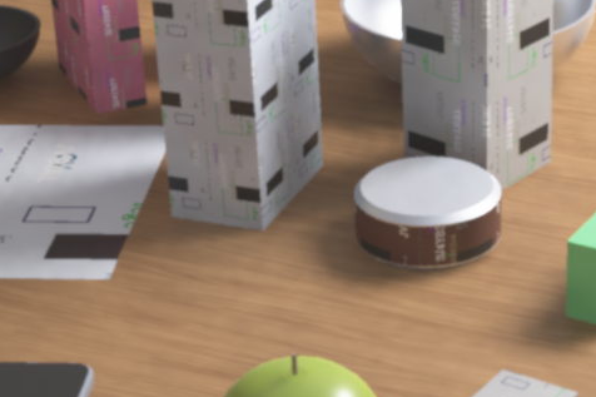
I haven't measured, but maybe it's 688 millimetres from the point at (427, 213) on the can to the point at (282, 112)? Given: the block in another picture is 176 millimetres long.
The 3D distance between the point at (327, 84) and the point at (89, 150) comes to 183 millimetres.
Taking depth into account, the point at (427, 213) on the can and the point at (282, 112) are 122 millimetres apart.
